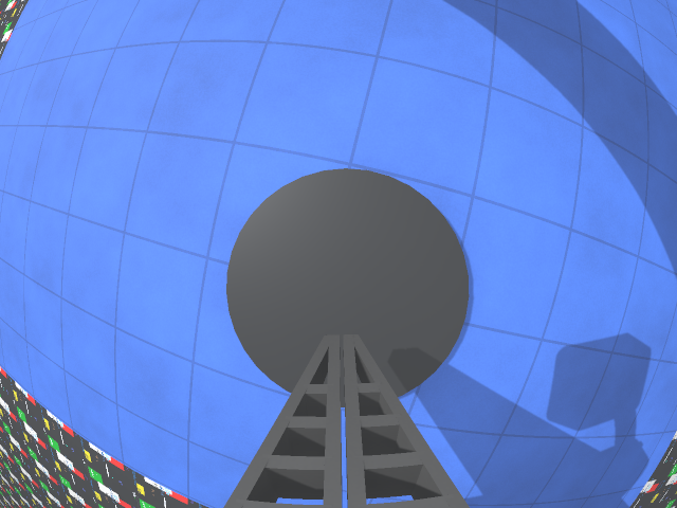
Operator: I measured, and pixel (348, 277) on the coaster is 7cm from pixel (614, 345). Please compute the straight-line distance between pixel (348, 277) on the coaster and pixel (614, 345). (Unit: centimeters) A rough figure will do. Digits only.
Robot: 7
